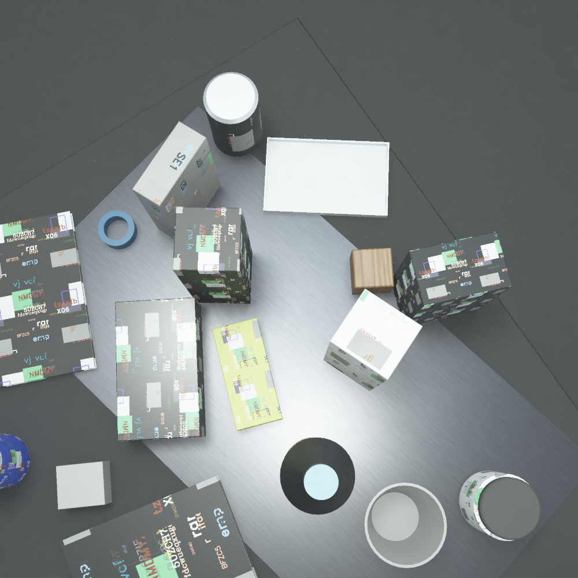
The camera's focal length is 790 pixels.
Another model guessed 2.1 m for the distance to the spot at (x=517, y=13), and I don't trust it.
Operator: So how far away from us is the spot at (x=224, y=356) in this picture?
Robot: 0.982 m
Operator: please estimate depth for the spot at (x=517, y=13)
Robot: 1.764 m
